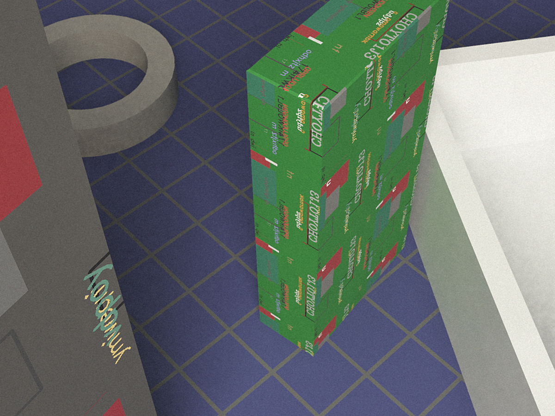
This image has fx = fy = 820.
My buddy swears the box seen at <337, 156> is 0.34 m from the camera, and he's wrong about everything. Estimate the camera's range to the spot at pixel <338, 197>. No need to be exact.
0.33 m
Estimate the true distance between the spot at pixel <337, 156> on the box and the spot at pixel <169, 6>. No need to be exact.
0.33 m
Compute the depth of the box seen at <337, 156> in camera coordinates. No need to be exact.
0.31 m
